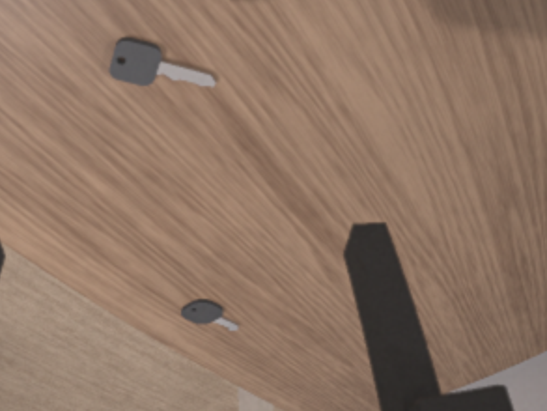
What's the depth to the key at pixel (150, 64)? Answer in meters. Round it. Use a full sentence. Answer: The distance from the camera to the key at pixel (150, 64) is 0.19 m.
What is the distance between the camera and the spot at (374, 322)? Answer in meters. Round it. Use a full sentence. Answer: Relative to the camera, the spot at (374, 322) sits at a depth of 0.1 m.
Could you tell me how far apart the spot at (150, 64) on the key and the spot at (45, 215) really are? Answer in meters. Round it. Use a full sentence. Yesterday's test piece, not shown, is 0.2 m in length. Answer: Between the spot at (150, 64) on the key and the spot at (45, 215), the distance is 0.11 m.
